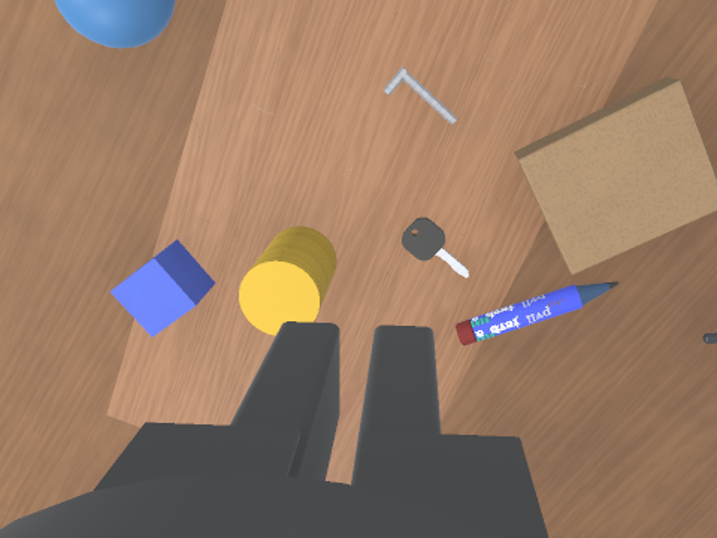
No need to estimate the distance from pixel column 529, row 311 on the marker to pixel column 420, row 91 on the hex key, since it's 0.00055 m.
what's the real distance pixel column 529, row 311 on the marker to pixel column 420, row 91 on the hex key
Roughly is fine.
Roughly 0.14 m. The 0.00055 m figure must have the wrong number or unit.

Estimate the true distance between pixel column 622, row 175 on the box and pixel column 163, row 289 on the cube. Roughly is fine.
It comes to 0.26 m.

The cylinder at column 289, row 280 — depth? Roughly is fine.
Its depth is about 0.33 m.

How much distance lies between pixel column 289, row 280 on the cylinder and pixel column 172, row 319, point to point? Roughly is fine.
roughly 0.09 m

